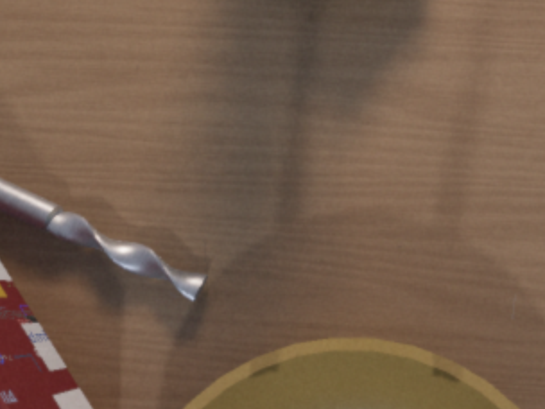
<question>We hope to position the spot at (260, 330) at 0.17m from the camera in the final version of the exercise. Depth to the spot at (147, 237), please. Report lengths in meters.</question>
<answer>0.191m</answer>
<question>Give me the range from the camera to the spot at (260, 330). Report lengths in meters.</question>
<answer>0.182m</answer>
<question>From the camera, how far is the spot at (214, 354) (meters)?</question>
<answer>0.183m</answer>
